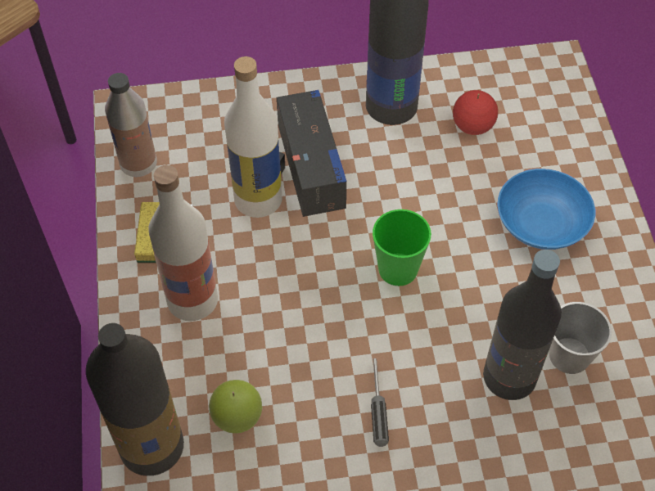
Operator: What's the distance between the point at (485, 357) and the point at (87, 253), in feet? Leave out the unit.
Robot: 4.4
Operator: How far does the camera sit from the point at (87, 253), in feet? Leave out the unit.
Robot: 8.3
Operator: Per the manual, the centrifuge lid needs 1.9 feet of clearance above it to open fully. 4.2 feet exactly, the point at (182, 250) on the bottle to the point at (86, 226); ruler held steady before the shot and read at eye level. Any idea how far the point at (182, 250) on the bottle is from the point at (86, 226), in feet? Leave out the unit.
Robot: 4.2
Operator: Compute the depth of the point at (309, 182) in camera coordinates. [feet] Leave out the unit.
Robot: 5.2
